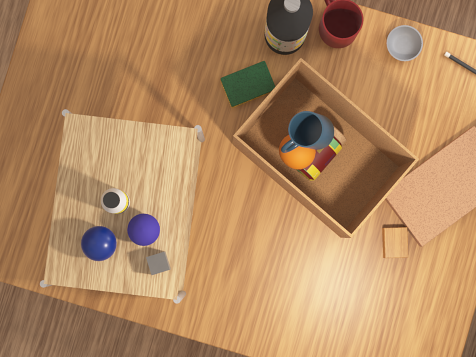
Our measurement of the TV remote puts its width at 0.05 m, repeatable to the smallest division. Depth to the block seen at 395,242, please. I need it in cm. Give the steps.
Actual size ≈ 5.2 cm
Endpoints: (382, 243), (407, 242)
Size in the image = √((407 - 382)² + (243 - 242)²) = 25 px
Focal length ≈ 1070 px
Distance = focal length × actual size / size in the image = 1070 × 5.2 / 25 = 222.6 cm
